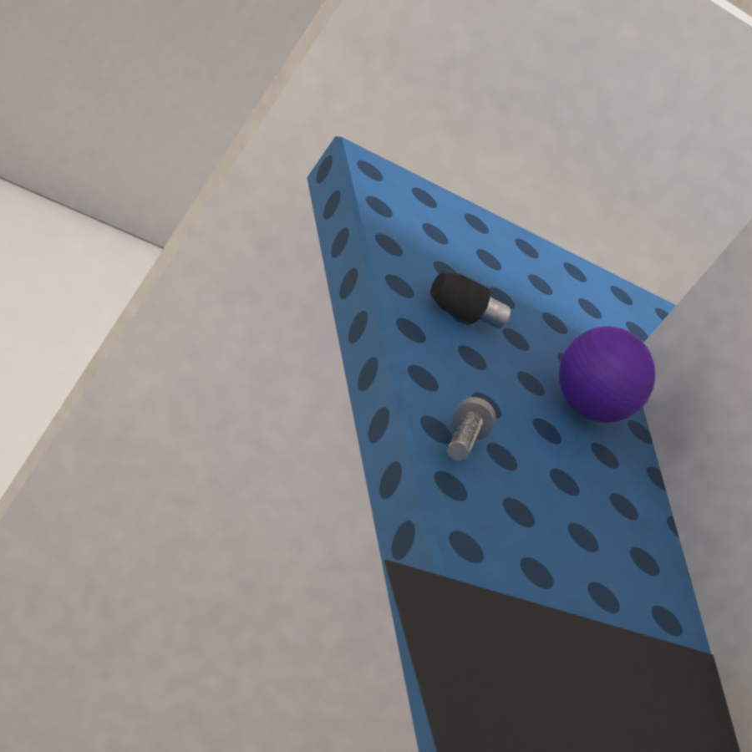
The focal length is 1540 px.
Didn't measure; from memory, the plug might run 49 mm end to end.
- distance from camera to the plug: 628 mm
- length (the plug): 36 mm
